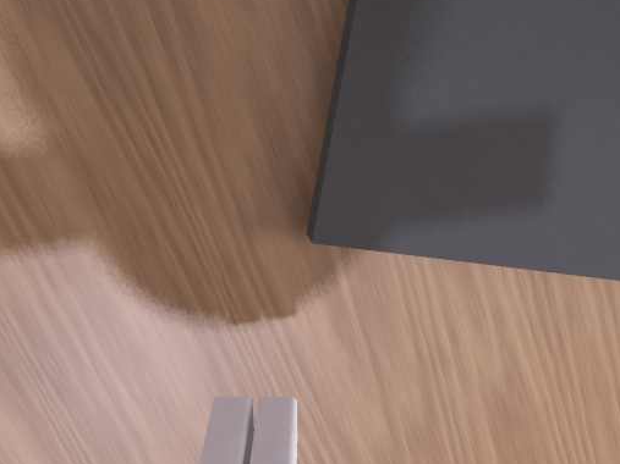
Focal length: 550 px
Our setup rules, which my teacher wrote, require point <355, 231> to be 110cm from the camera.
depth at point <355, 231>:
10.9cm
